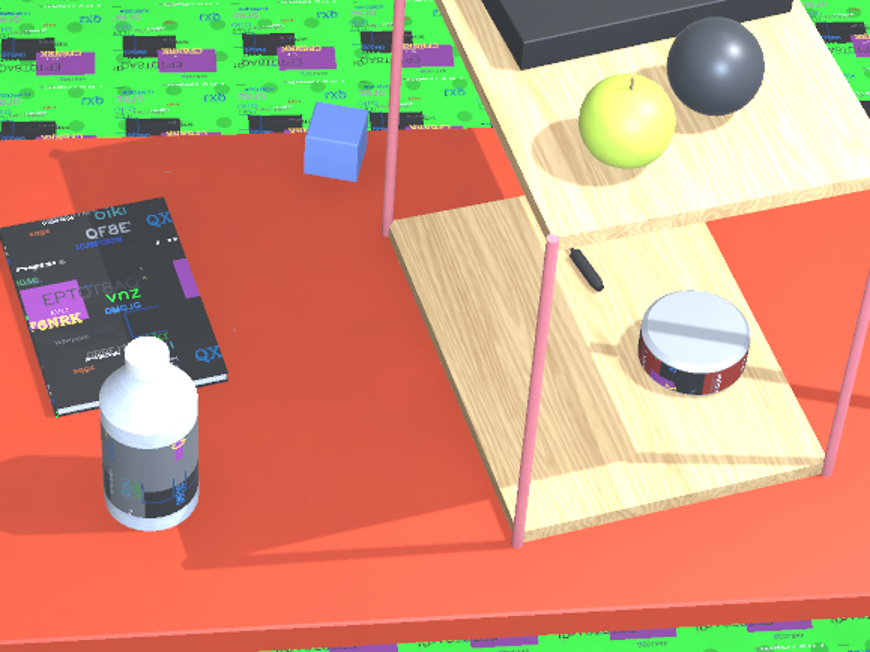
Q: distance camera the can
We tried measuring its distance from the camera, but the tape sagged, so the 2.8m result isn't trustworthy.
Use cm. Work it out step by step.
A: True size ≈ 8.3 cm
Edge pixels: (641, 334), (748, 352)
Size in pixels = sqrt((748 - 641)^2 + (352 - 334)^2) = 109 px
Focal length ≈ 2840 px
Depth = focal length * true size / size in pixels = 2840 * 8.3 / 109 = 216.3 cm
